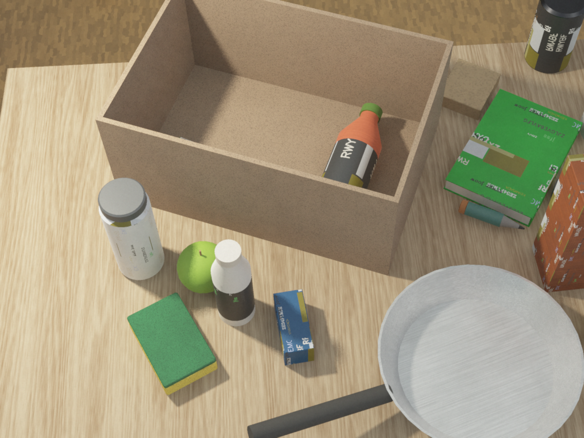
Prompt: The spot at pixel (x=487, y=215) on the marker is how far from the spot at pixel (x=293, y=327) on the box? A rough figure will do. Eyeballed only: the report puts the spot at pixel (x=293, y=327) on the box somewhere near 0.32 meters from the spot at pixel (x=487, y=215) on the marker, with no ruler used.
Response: Straight line: 0.31 meters.

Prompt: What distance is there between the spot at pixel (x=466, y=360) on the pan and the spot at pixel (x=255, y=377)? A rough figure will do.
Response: That's roughly 0.26 meters.

